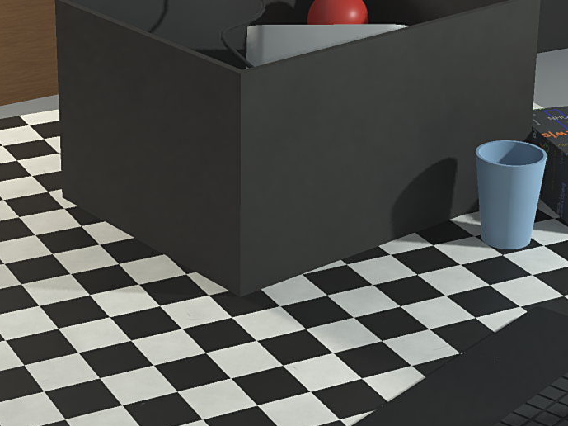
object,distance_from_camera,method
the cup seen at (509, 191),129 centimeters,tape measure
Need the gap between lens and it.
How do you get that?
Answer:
Depth = 129.0 cm (as stated)
Answer: 129.0 cm
